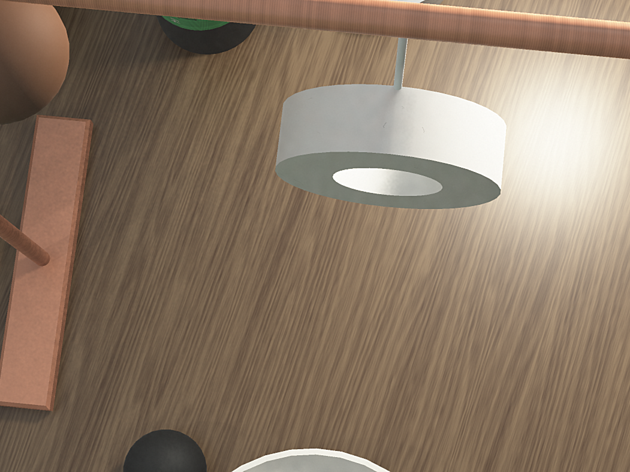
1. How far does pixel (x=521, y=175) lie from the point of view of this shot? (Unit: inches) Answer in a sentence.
The distance between the lens and pixel (x=521, y=175) is 29.2 in.
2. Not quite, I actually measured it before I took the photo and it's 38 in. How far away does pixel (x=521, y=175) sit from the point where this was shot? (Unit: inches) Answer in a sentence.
The z-distance from the camera to pixel (x=521, y=175) is 38 in.
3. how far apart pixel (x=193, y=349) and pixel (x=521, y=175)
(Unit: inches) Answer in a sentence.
From pixel (x=193, y=349) to pixel (x=521, y=175) it is 10.5 in.
